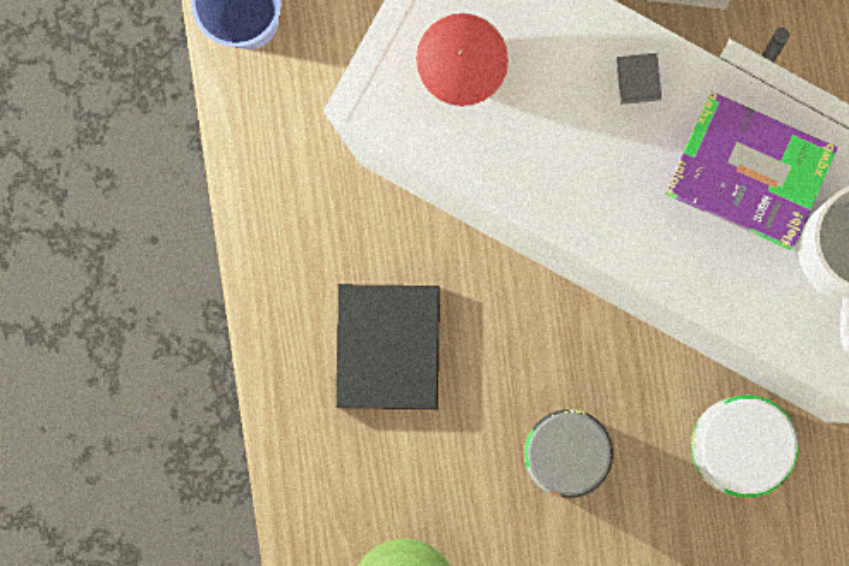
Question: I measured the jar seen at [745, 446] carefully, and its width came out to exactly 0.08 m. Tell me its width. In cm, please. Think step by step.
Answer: Real size ≈ 8.0 cm (as stated)
So the width is 8.0 cm.
